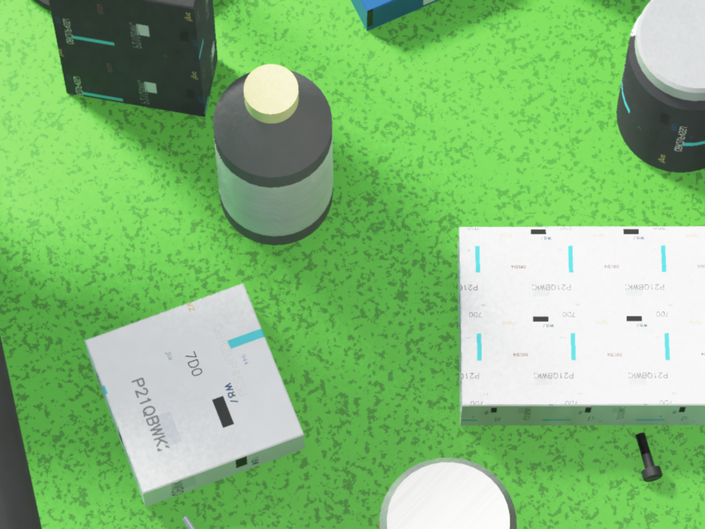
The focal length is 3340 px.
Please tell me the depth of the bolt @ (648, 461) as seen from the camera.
1.91 metres.
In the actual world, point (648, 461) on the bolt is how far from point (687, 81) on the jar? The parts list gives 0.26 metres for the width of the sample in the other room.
0.22 metres.
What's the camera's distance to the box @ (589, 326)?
1.91 metres.
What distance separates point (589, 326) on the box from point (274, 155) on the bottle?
0.21 metres.
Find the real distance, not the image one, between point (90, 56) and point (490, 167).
0.25 metres.
